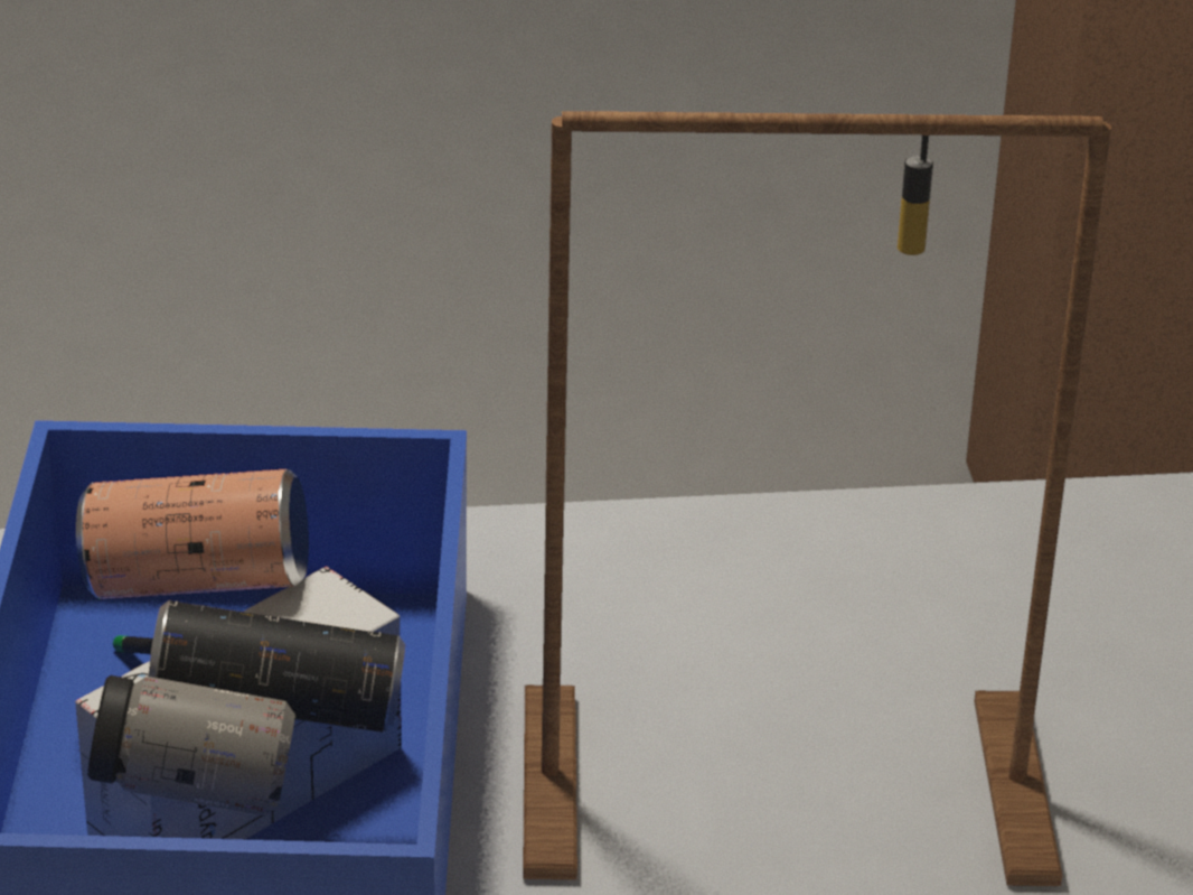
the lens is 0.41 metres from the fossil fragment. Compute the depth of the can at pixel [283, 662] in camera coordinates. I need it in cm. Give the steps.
True size: about 13.3 cm
Edge pixels: (152, 647), (399, 685)
Apparent size = sqrt((399 - 152)^2 + (685 - 647)^2) = 250 px
Focal length: about 3130 px
Depth = focal length * true size / apparent size = 3130 * 13.3 / 250 = 166.5 cm
